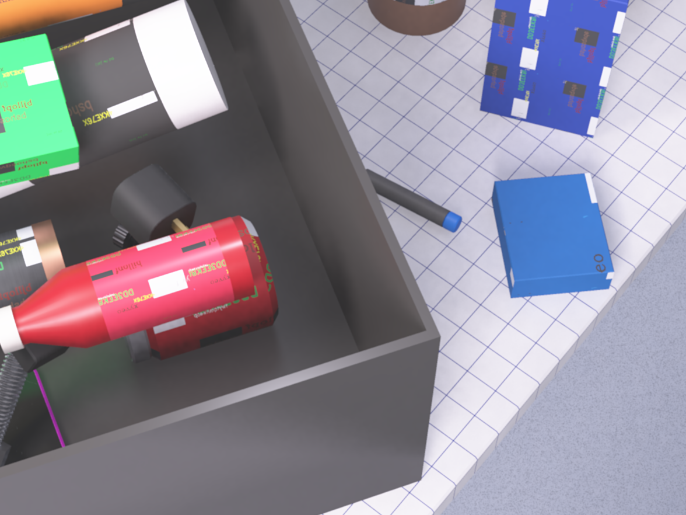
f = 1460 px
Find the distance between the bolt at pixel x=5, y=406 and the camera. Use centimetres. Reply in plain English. The distance between the lens and the bolt at pixel x=5, y=406 is 102.2 centimeters.
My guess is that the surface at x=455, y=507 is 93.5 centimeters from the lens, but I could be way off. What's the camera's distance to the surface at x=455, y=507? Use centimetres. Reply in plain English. The surface at x=455, y=507 is at a depth of 180.9 centimeters.
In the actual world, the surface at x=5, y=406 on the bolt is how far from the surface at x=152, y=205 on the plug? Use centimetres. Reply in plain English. The 3D distance between the surface at x=5, y=406 on the bolt and the surface at x=152, y=205 on the plug comes to 17.4 centimeters.
